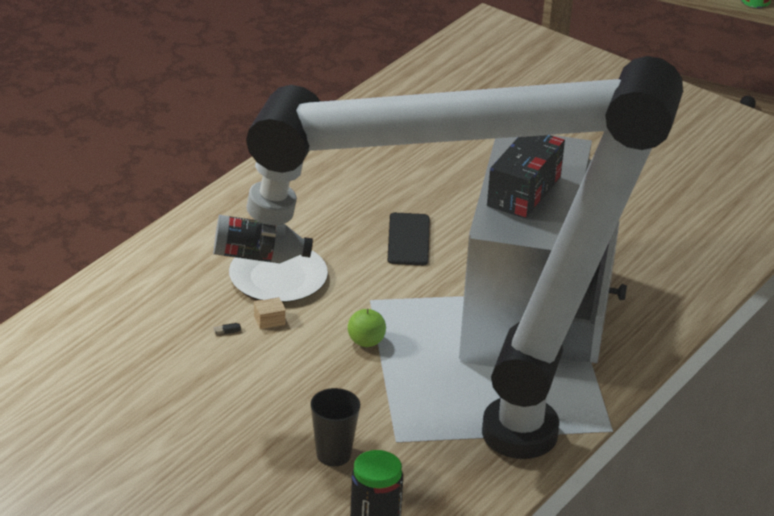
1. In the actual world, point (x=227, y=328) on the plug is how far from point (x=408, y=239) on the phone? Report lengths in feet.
roughly 1.3 ft
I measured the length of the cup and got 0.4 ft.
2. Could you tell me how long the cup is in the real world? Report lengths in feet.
0.4 ft
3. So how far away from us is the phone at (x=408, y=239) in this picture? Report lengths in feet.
roughly 11.8 ft
